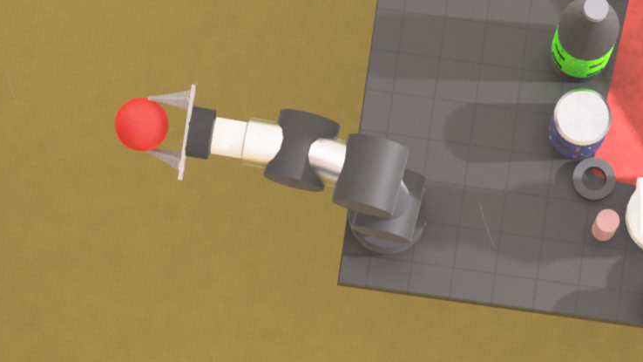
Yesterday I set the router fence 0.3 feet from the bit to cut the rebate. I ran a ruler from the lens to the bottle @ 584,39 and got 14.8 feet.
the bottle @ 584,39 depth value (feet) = 14.8
